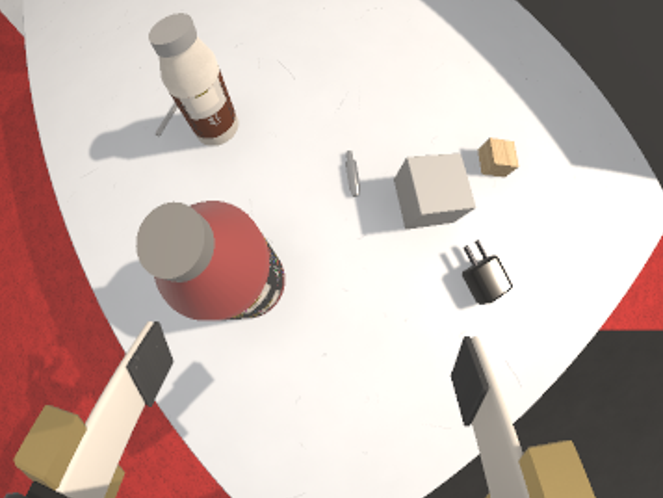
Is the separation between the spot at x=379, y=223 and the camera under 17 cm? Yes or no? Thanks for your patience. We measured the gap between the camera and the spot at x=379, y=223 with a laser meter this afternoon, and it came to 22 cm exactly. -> no
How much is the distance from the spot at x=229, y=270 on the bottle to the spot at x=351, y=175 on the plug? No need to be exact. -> 13 cm
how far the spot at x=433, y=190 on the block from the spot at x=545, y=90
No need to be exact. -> 20 cm
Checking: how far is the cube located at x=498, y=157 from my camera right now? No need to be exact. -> 21 cm
